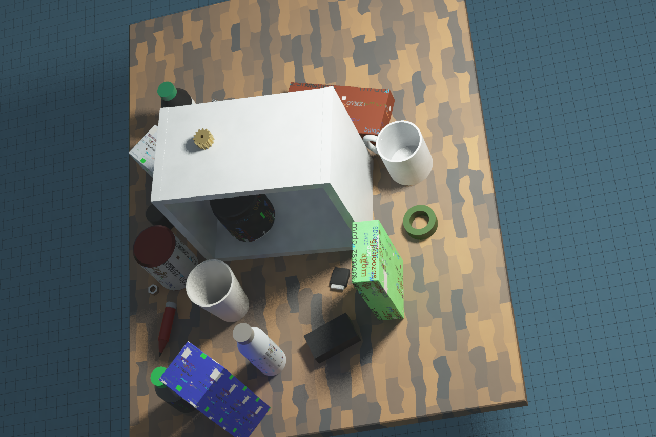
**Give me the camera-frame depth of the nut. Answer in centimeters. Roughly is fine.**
204 cm

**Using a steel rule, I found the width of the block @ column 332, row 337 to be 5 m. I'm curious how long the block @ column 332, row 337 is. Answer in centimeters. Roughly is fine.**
8 cm

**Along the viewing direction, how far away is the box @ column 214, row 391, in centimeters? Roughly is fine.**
172 cm

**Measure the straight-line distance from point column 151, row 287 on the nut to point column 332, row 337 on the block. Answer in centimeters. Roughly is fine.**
35 cm

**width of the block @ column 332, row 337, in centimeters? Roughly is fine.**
That 5 m doesn't fit this picture. I'd estimate 5 cm.

